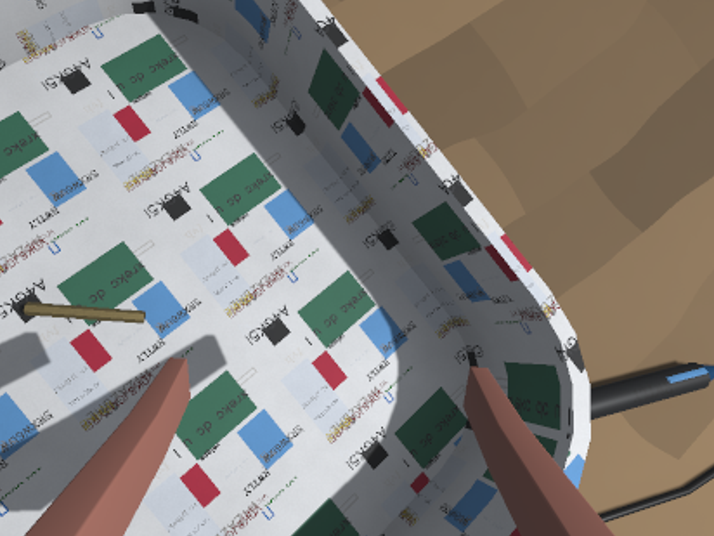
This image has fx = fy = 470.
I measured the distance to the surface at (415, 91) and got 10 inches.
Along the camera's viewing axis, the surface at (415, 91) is 10 inches out.
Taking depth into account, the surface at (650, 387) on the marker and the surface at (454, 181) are 6.6 inches apart.
